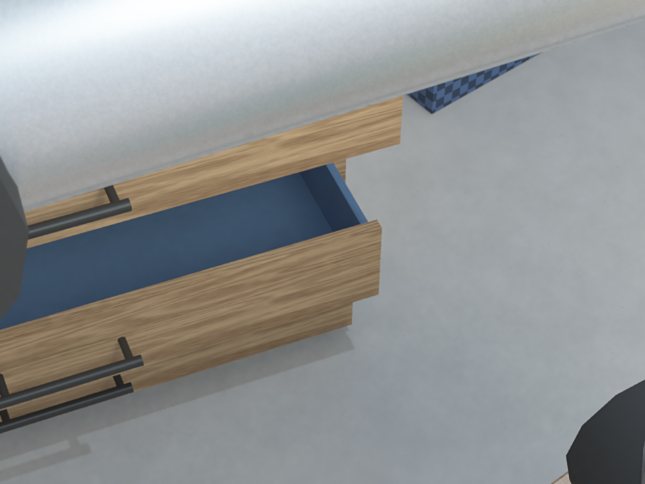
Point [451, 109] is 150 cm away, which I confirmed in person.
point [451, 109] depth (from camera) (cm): 150
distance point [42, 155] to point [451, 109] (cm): 123
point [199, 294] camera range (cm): 112.1
